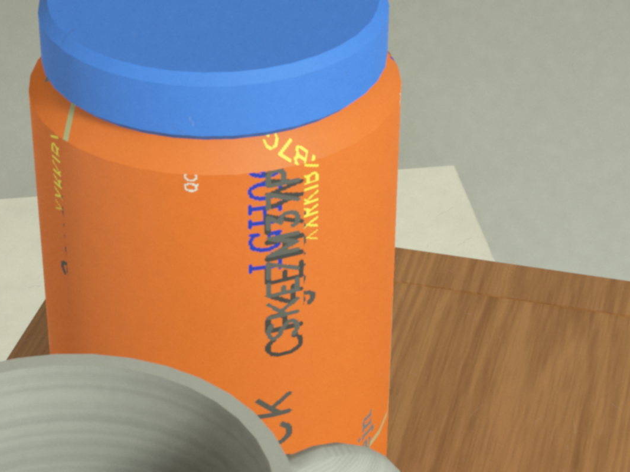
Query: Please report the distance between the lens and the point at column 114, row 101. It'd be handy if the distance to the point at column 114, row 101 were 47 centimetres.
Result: It's 38 centimetres away.
